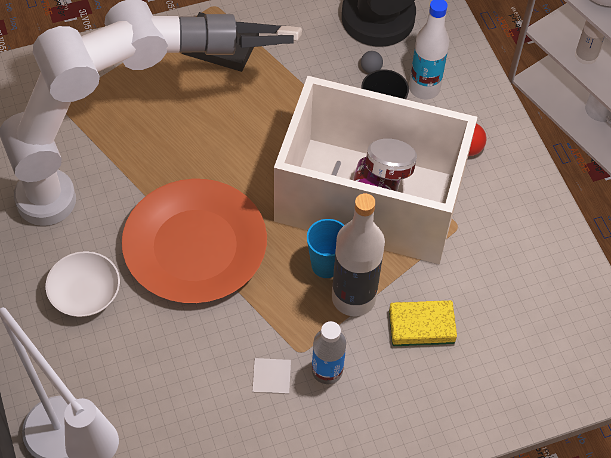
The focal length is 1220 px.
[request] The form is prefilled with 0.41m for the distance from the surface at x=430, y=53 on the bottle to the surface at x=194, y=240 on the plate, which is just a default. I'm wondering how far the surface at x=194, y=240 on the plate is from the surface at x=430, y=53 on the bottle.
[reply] 0.54m
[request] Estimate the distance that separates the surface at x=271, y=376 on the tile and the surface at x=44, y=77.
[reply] 0.6m
